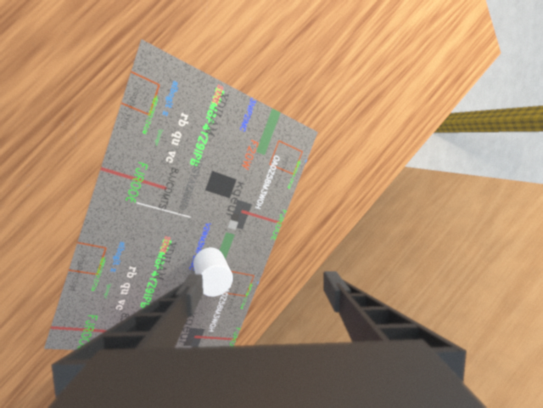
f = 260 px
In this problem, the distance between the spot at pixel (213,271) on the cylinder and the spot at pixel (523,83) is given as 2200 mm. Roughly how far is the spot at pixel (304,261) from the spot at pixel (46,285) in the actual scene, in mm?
About 313 mm
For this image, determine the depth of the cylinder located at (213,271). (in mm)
About 284 mm
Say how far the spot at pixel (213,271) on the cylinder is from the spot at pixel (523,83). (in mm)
2200 mm
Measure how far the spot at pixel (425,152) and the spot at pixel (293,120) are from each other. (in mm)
About 1343 mm
